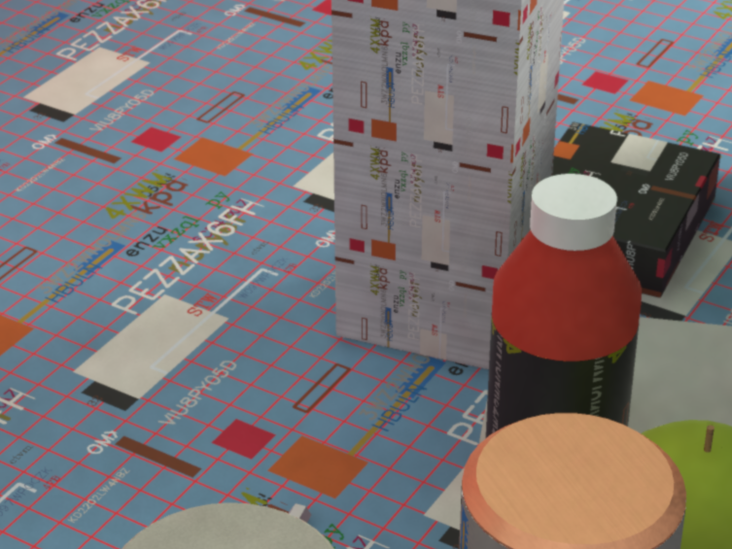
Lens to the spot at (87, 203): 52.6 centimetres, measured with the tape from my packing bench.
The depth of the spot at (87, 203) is 52.6 centimetres.
